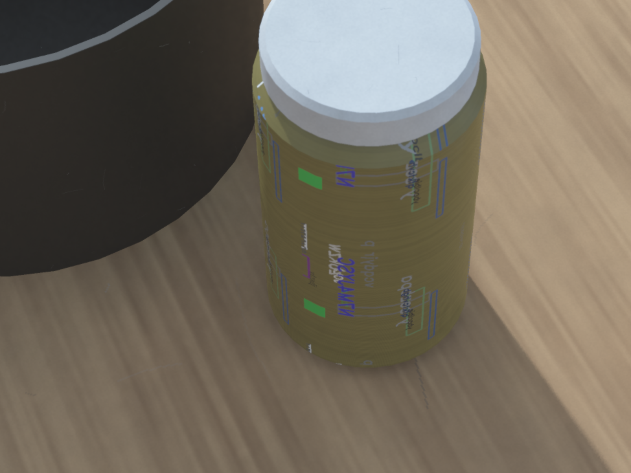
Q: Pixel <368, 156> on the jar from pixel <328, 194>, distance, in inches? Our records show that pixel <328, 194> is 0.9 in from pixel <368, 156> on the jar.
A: 0.9 in.
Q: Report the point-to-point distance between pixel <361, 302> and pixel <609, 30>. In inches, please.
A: About 8.1 in.
